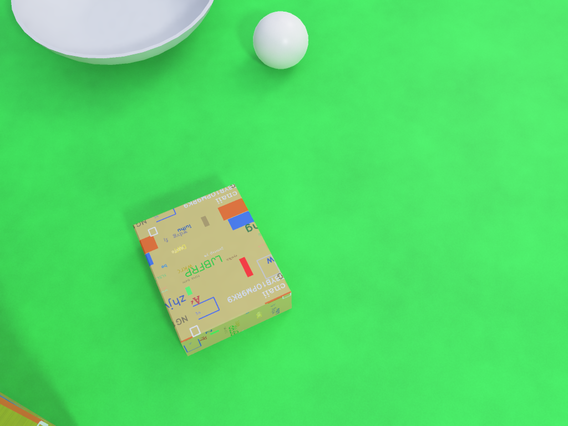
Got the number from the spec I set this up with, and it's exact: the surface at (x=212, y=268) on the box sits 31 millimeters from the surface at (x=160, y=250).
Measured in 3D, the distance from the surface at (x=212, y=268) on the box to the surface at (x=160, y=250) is 31 millimeters.
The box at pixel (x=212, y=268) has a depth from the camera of 324 millimeters.
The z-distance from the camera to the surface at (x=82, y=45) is 434 millimeters.
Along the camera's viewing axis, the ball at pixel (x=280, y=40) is 396 millimeters out.
